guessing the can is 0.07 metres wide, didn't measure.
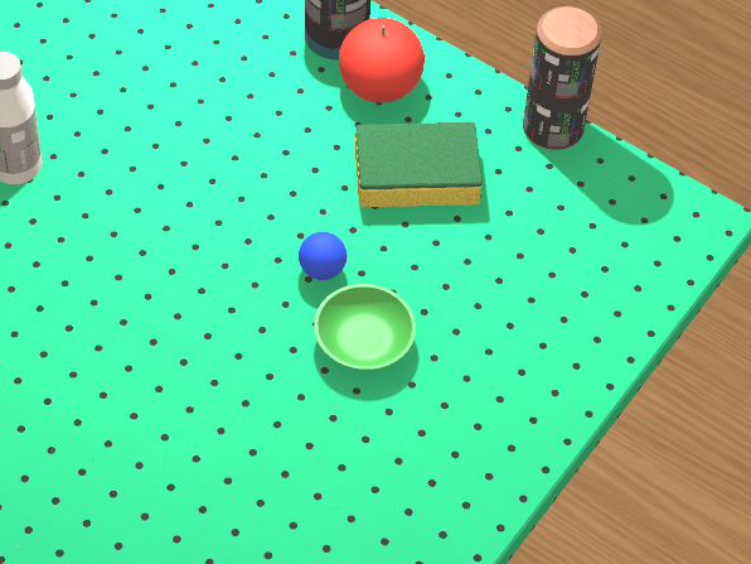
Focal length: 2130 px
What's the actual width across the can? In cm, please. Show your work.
Depth ≈ 177.6 cm
Endpoints: (530, 73), (591, 83)
Apparent size = √((591 - 530)² + (83 - 73)²) = 62 px
Real size = depth × apparent size / focal length = 177.6 × 62 / 2130 = 5.2 cm
